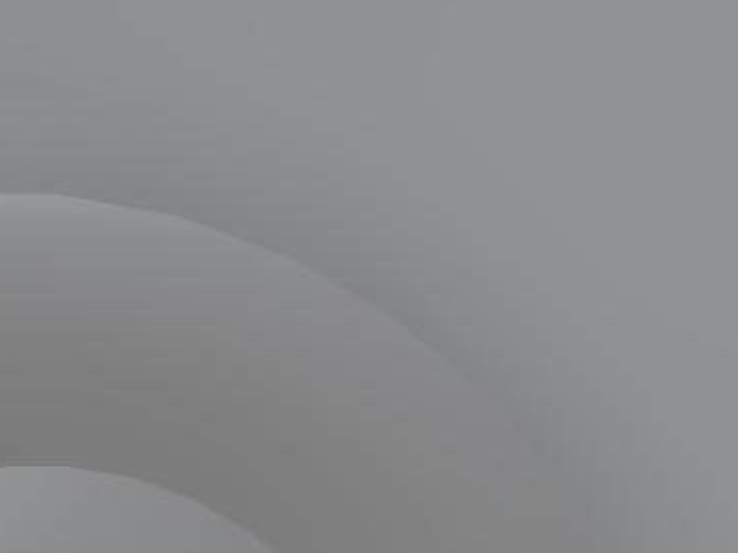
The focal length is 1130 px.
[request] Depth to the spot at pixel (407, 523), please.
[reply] The distance from the camera to the spot at pixel (407, 523) is 191 mm.
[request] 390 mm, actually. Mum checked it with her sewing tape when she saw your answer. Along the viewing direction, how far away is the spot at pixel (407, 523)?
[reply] The distance between the lens and the spot at pixel (407, 523) is 390 mm.
